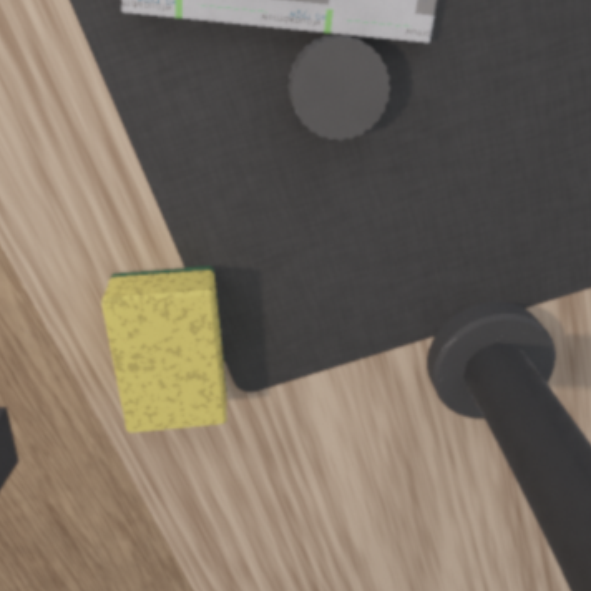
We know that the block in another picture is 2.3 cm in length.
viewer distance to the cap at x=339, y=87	36 cm
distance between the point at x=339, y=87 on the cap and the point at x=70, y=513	130 cm
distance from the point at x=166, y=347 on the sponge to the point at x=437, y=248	19 cm
